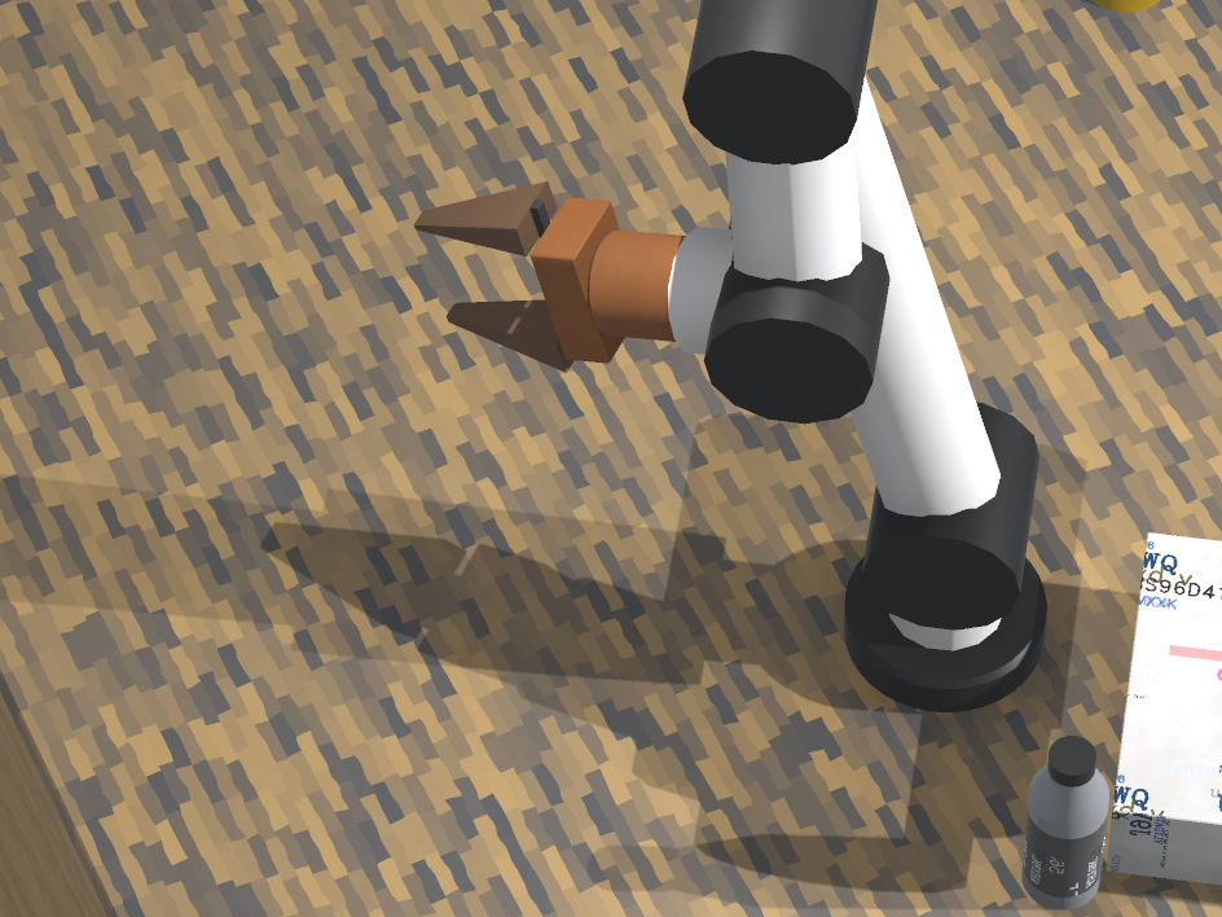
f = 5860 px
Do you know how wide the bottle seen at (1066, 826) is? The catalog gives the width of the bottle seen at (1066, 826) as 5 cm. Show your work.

Physical span = 5.0 cm (from the question)
So the width is 5.0 cm.
